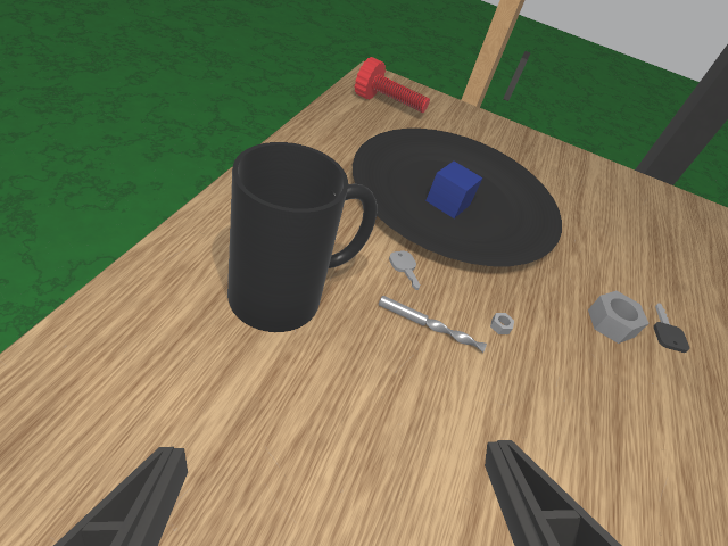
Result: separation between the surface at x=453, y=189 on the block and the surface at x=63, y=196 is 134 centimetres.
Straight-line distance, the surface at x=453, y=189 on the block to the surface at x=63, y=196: 134 centimetres.
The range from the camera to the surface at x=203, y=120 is 178 centimetres.
